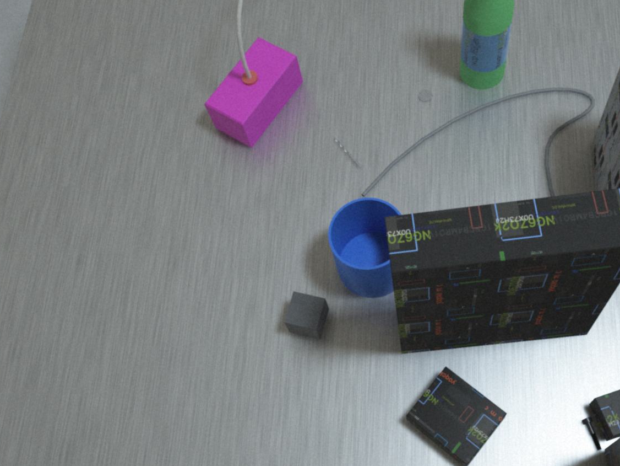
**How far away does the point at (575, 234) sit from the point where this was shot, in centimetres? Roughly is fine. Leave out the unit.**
68

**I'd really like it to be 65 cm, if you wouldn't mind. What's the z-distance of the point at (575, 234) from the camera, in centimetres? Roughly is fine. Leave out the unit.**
68

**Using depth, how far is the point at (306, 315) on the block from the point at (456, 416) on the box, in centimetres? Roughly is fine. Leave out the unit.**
21

